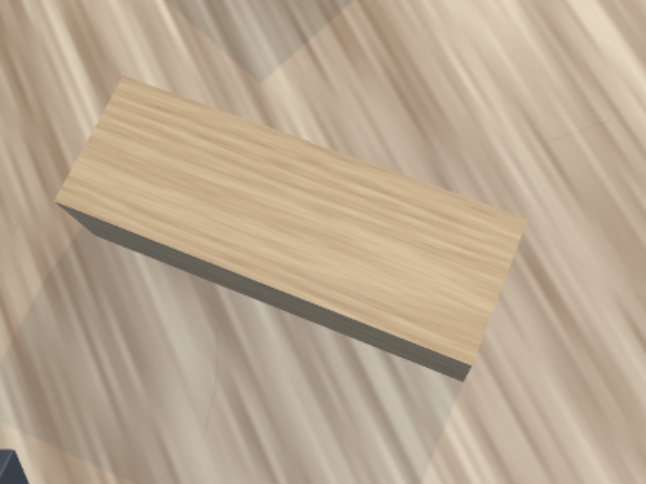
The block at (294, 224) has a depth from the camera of 14.5 cm.
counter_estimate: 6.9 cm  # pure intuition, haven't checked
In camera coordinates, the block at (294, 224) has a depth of 14.5 cm.
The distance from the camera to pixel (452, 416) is 14.8 cm.
